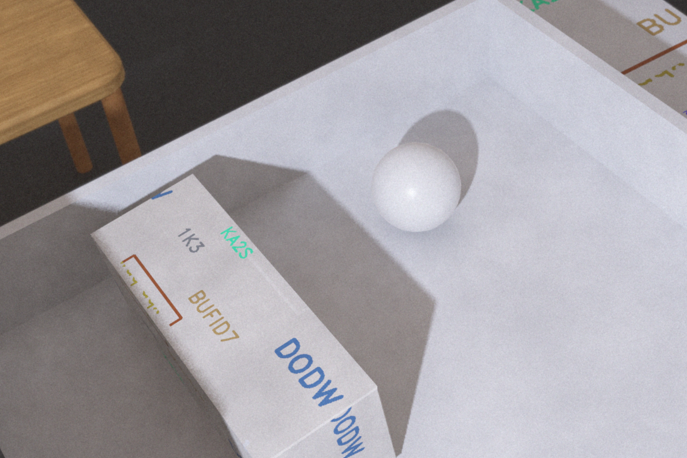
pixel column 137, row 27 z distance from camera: 226.1 cm
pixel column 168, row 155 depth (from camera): 70 cm
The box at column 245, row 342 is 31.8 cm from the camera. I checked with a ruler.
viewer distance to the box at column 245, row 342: 31.8 cm
